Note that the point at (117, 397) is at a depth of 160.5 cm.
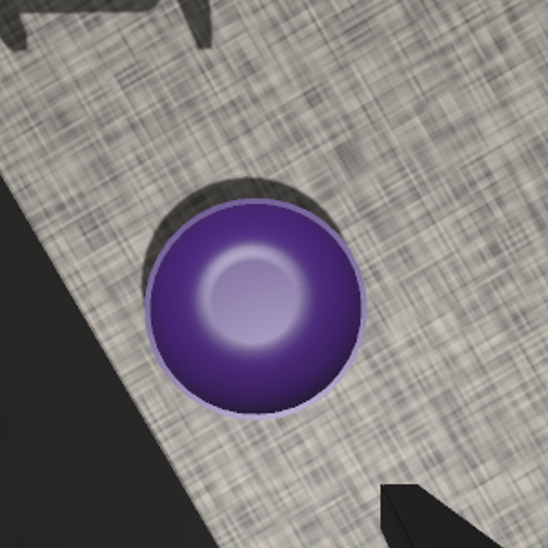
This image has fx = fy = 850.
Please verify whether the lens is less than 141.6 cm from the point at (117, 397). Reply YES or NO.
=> NO
